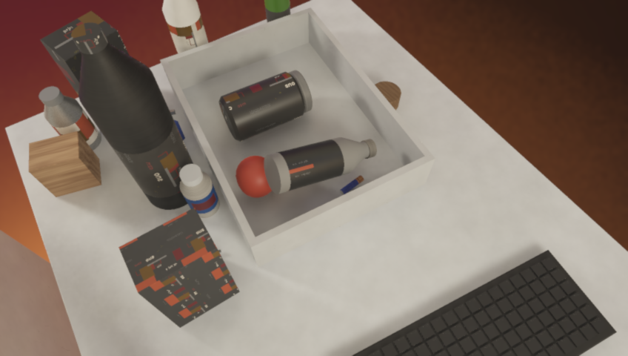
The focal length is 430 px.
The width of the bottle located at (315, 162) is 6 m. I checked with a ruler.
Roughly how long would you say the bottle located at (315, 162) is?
18 centimeters.

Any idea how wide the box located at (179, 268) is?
9 centimeters.

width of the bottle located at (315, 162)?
I think there's been a mix-up: it looks like 6 centimeters, not 6 m.

